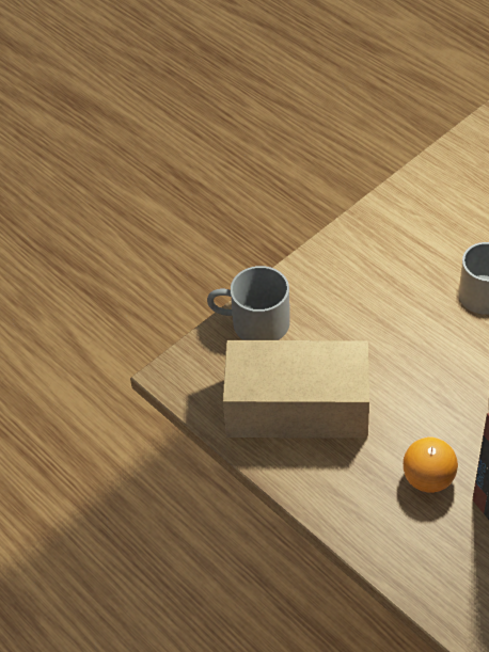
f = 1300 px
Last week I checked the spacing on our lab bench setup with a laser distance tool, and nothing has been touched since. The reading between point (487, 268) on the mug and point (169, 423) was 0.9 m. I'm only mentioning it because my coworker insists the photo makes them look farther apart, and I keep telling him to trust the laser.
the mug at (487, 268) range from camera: 1.9 m
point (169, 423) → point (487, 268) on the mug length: 0.9 m
